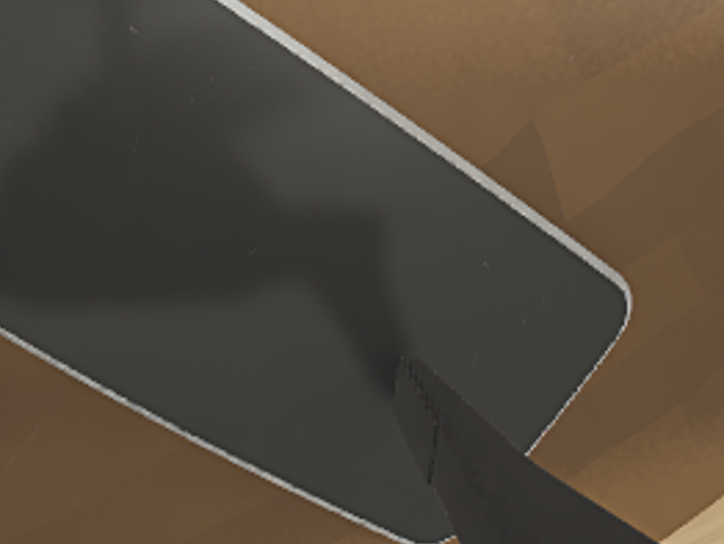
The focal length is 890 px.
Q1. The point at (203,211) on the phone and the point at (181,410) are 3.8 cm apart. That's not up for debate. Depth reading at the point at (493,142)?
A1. The depth is 16.4 cm.

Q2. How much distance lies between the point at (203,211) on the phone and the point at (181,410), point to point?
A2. 3.8 cm

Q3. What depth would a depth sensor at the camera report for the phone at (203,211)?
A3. 14.6 cm from the camera.

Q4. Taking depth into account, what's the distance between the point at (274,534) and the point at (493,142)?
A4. It comes to 9.1 cm.

